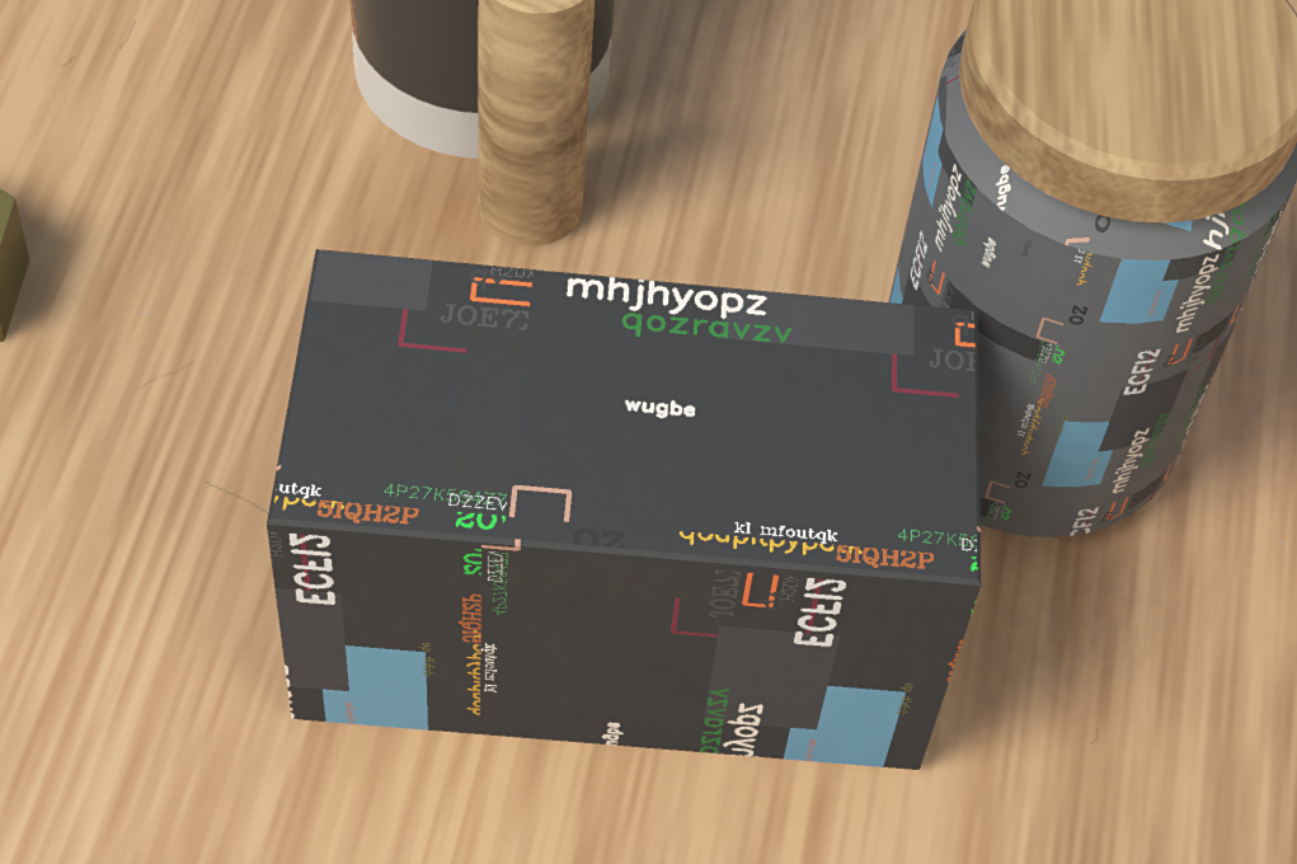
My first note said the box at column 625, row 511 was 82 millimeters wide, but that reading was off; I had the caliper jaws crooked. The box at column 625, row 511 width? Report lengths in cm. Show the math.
Depth ≈ 41.9 cm
Opposite edges: (274, 481), (980, 547)
Size in pixels = √((980 - 274)² + (547 - 481)²) = 709 px
Focal length ≈ 2440 px
Real size = depth · size in pixels / focal length = 41.9 · 709 / 2440 = 12.2 cm
